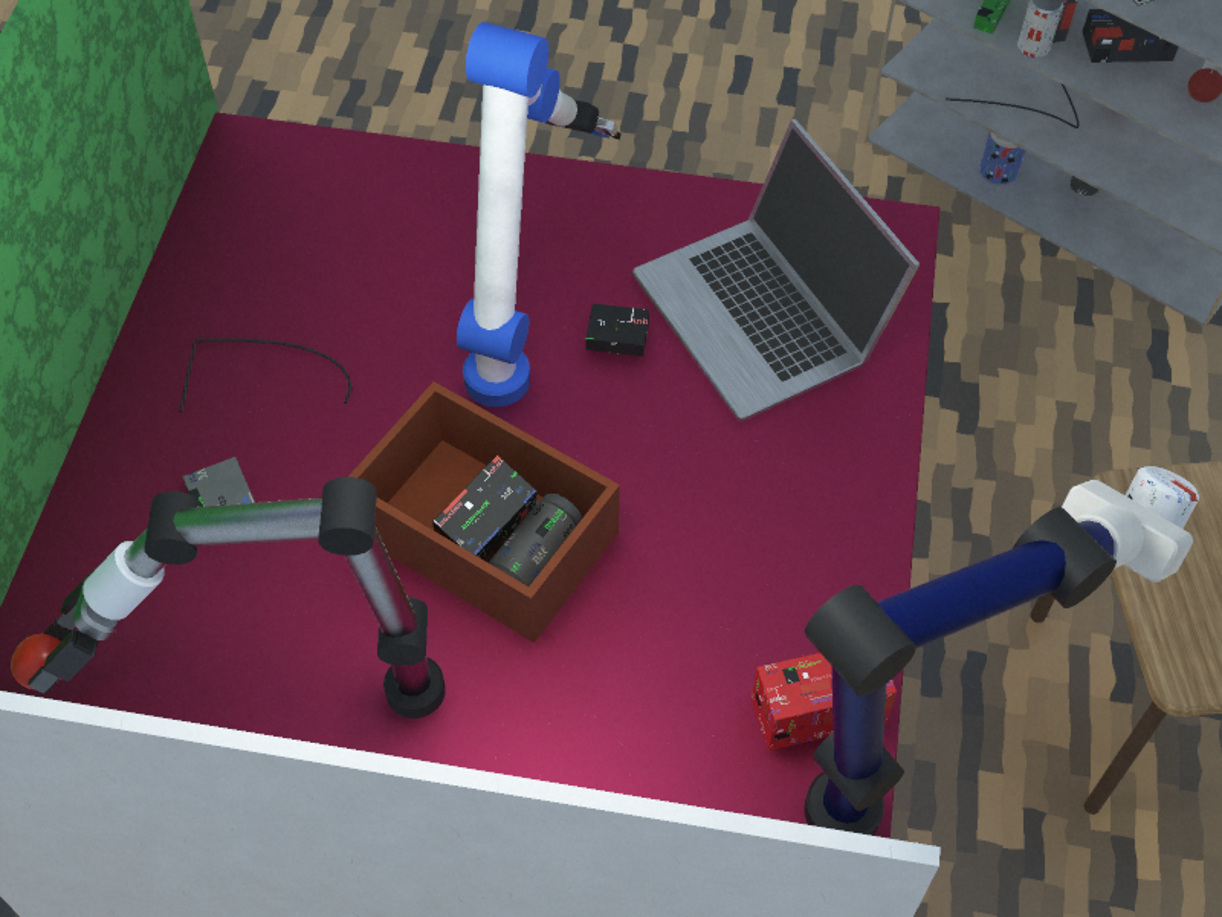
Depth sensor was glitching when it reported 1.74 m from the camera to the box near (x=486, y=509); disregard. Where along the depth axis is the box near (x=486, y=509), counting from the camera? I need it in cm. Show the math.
Real size: about 12.0 cm
Endpoints: (455, 542), (520, 475)
Size in pixels = sqrt((520 - 455)^2 + (542 - 475)^2) = 93 px
Focal length: about 1610 px
Depth = focal length * real size / size in pixels = 1610 * 12.0 / 93 = 207.7 cm
